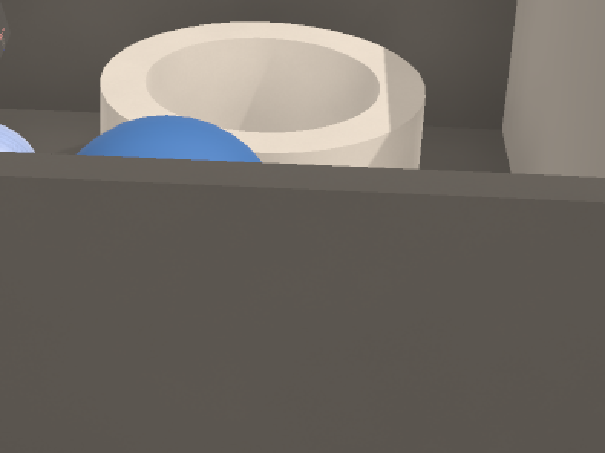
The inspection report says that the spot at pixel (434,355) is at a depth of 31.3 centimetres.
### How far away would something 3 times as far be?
93.9 centimetres

